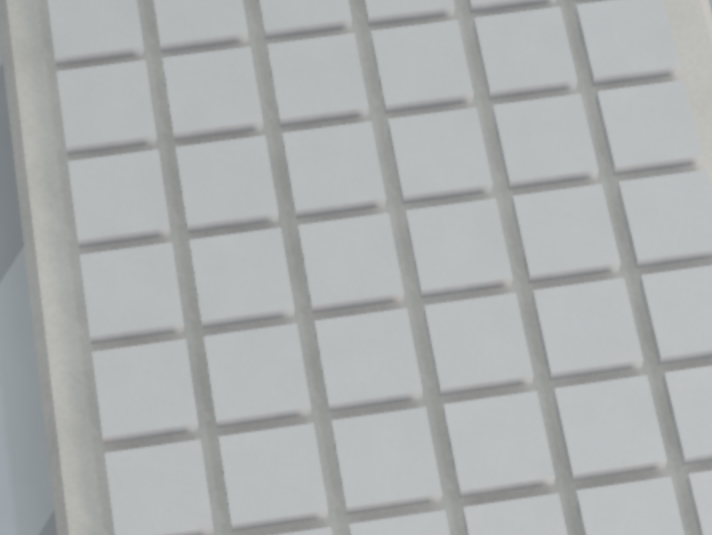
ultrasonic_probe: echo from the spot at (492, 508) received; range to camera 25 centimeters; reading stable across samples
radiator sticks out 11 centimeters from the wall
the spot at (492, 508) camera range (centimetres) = 25
